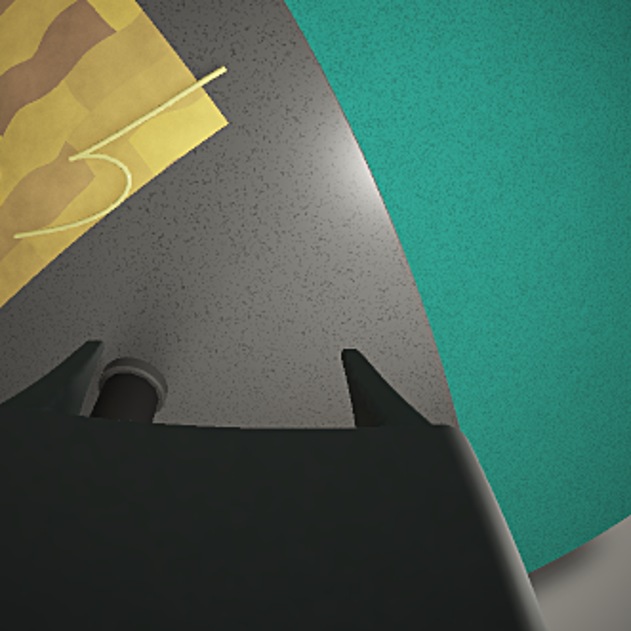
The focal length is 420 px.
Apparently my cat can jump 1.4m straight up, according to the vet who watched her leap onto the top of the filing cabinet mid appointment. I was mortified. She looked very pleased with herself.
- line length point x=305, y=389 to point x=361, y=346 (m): 0.093
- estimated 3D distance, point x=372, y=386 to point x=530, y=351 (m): 1.686
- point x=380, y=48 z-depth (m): 0.954
